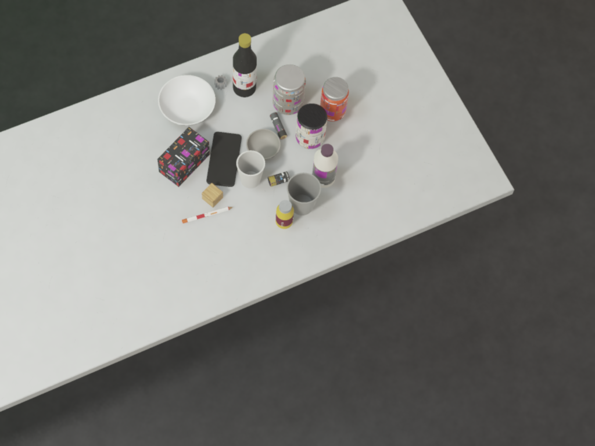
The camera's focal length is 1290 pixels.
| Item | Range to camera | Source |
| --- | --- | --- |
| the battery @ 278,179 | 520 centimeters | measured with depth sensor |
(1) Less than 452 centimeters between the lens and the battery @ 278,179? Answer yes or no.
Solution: no
